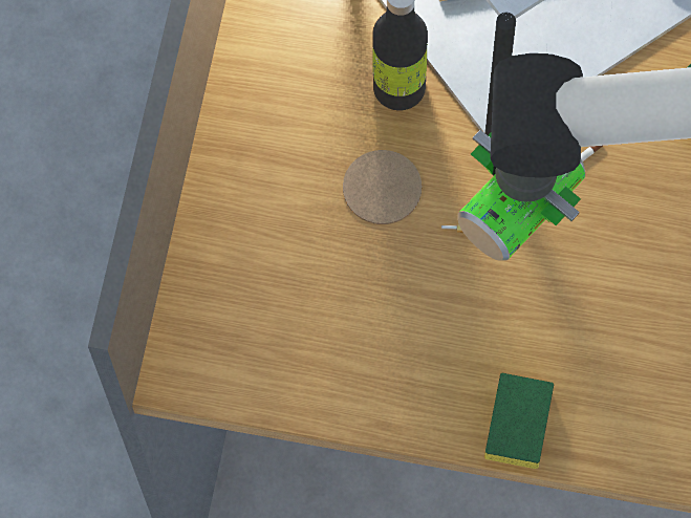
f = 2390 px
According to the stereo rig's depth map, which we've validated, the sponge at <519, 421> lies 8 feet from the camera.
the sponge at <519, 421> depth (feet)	8
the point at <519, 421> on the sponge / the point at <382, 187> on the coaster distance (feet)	1
